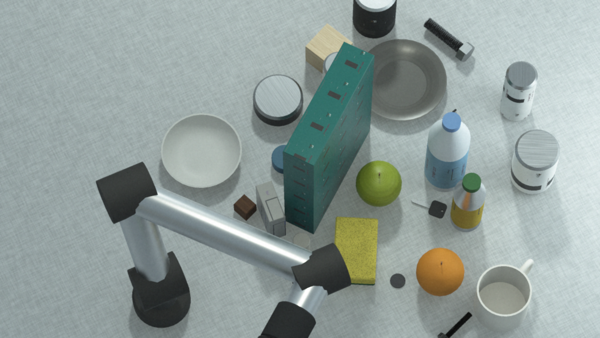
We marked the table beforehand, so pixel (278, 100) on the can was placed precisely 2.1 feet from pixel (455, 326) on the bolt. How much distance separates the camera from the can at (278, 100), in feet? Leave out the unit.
16
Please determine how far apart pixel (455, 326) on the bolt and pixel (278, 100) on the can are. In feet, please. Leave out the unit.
2.1
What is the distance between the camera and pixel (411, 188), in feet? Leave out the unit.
15.9
